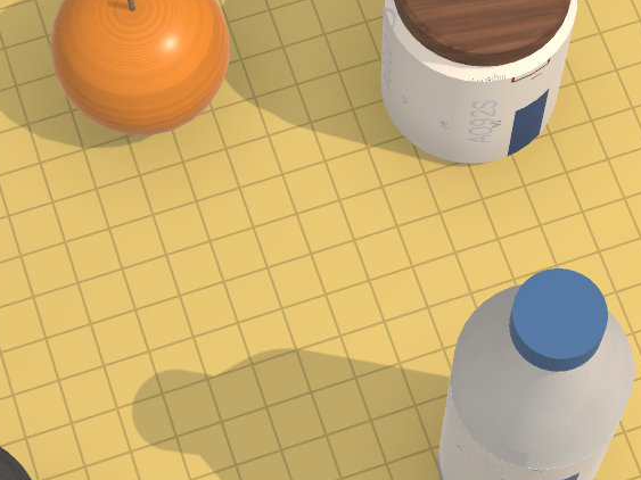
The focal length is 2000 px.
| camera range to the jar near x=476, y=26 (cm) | 75 |
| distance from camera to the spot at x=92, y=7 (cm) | 80 |
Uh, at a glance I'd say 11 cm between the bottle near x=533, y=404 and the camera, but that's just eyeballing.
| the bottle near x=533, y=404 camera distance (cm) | 65 |
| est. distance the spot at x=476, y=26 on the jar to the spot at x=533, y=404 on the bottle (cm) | 17 |
